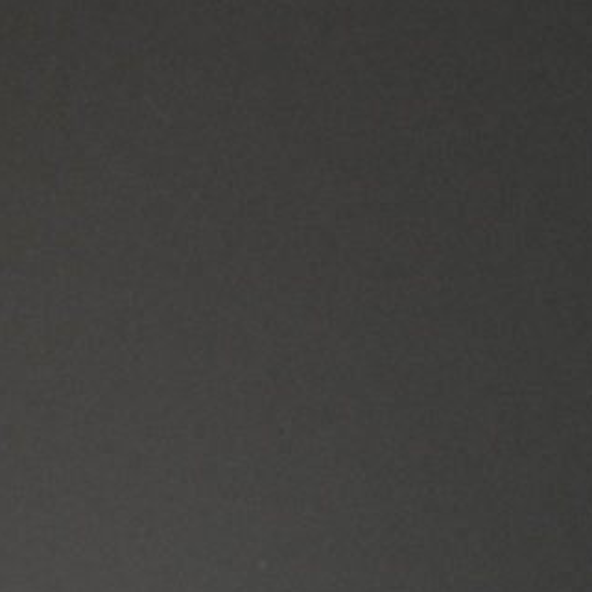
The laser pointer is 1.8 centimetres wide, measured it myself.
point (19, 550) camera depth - 21.1 centimetres.
